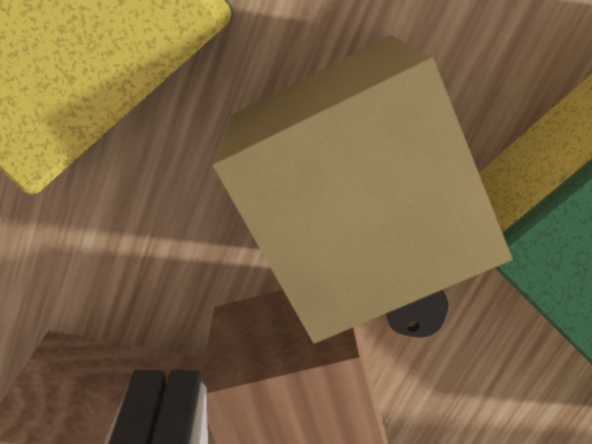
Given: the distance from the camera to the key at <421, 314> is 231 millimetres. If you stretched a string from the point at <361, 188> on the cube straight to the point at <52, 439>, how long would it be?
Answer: 123 millimetres.
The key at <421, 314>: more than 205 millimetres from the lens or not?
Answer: Yes.
